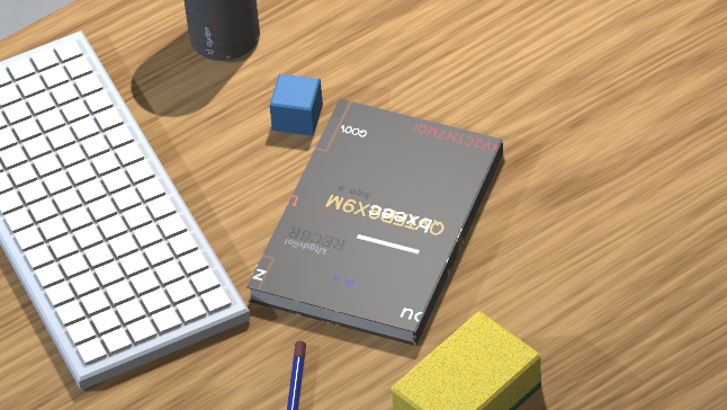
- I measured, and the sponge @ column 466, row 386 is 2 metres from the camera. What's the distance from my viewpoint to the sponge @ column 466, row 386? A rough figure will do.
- 2 metres.
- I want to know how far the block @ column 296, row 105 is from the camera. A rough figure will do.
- 2.1 metres.
